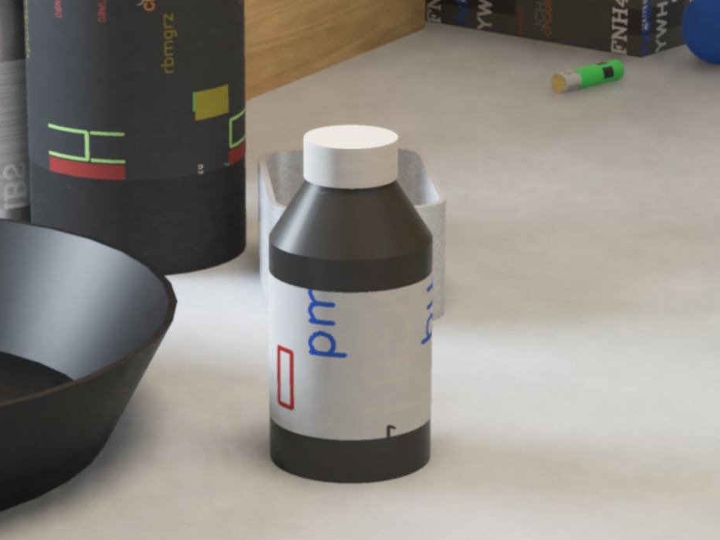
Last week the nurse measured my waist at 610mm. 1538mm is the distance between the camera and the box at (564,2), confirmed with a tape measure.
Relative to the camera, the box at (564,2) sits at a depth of 1538mm.
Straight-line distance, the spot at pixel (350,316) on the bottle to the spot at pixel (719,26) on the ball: 613mm.
